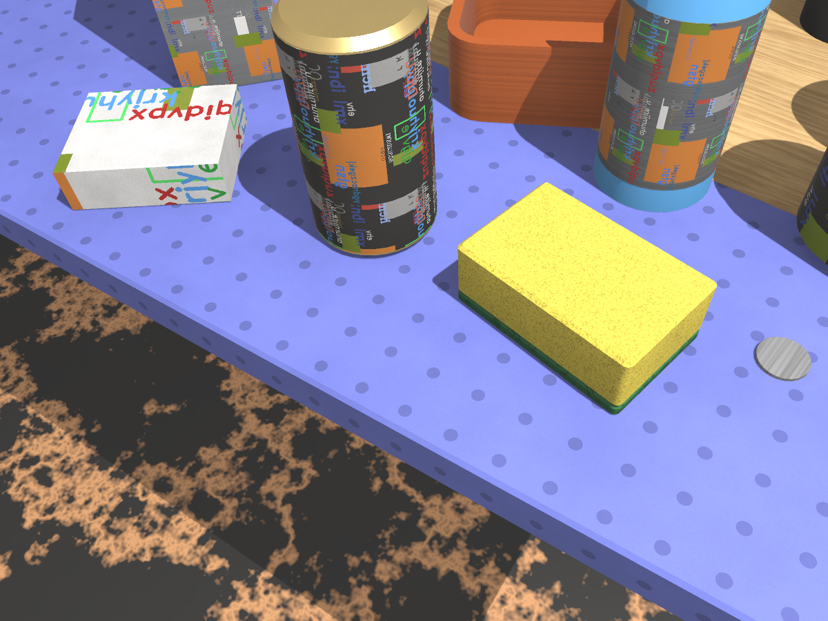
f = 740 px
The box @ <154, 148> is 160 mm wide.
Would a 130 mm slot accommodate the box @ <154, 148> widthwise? No
